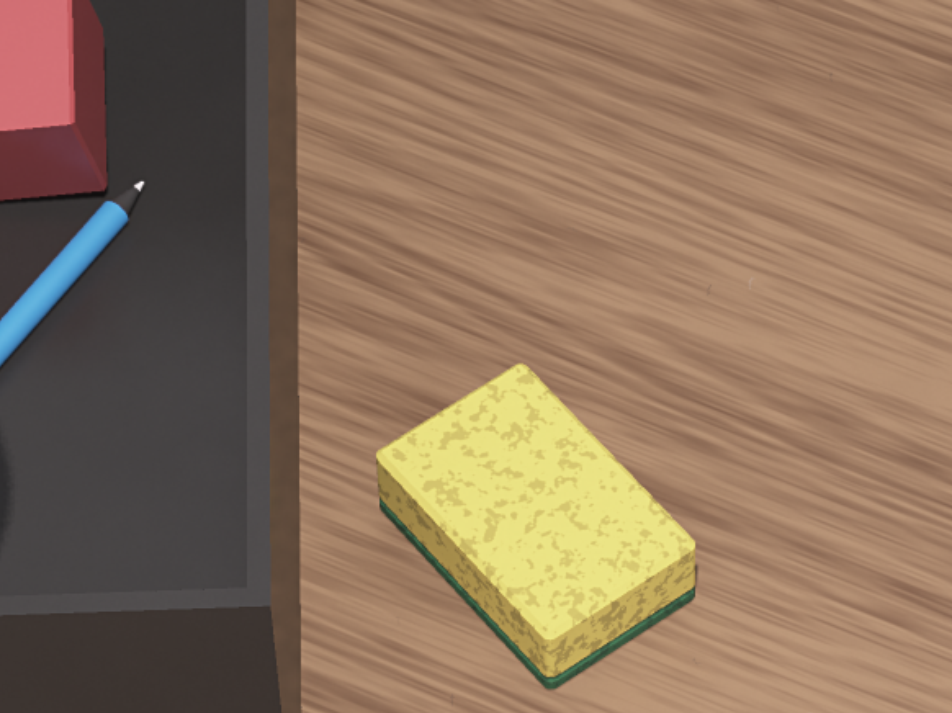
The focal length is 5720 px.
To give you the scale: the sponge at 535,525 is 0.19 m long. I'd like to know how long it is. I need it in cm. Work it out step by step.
True size: about 19.0 cm (as stated)
No estimate is needed, so the answer is 19.0 cm.
